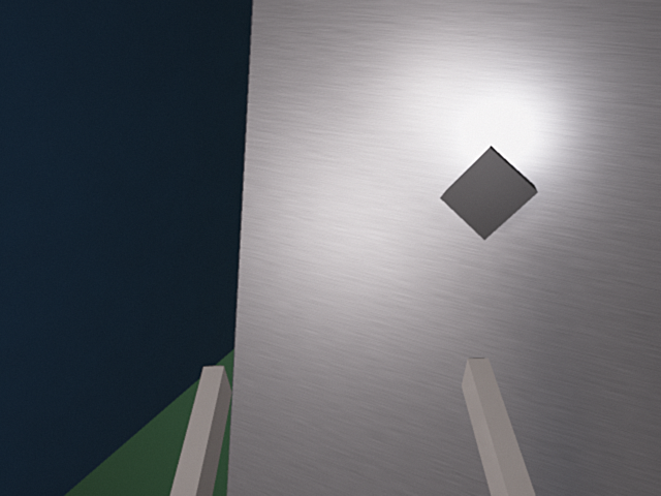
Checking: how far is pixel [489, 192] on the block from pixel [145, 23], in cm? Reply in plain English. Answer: Somewhere around 60.6cm.
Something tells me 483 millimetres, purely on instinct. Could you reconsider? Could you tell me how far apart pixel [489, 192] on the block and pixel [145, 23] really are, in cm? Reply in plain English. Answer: That's roughly 60.6cm.
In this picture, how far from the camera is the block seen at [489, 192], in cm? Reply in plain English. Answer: Estimated at 25.9cm.
